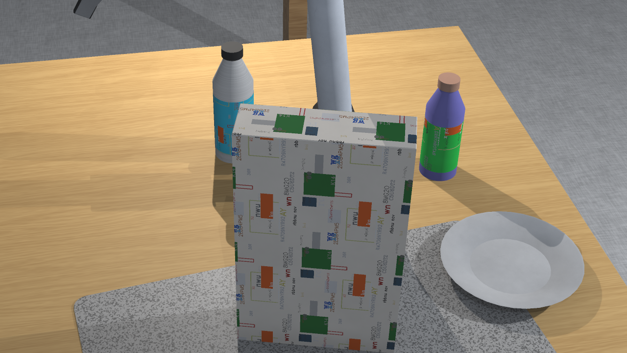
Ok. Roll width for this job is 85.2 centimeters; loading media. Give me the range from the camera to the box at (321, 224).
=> Roughly 106.4 centimeters.
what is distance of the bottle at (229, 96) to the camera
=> 138.7 centimeters, roughly.
